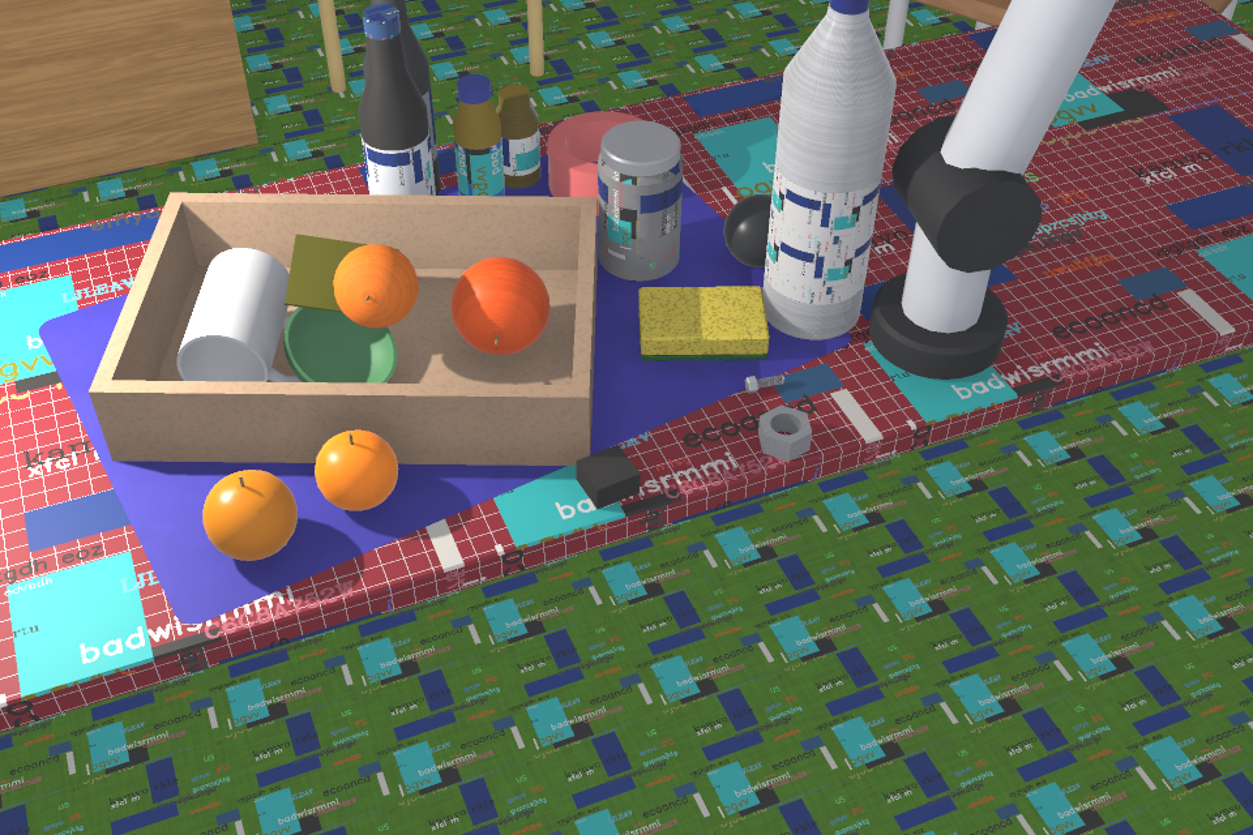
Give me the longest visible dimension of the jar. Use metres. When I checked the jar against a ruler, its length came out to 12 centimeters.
Along its longest axis, the jar measures 0.12 m.
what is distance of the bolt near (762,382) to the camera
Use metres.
The camera depth at the bolt near (762,382) is 1.008 m.
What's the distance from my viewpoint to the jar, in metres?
The range from the camera to the jar is 1.042 m.
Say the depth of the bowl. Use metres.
The distance from the camera to the bowl is 1.016 m.
